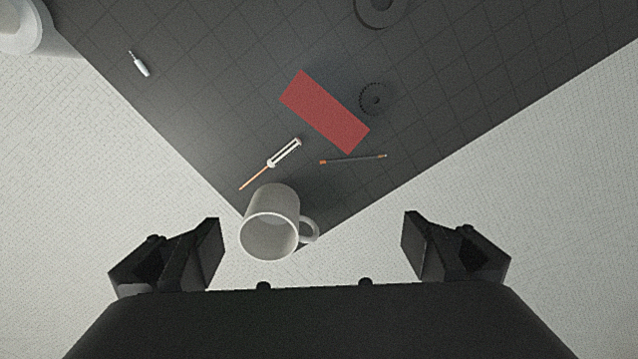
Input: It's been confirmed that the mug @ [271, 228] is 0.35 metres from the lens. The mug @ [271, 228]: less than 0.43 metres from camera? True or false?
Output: true
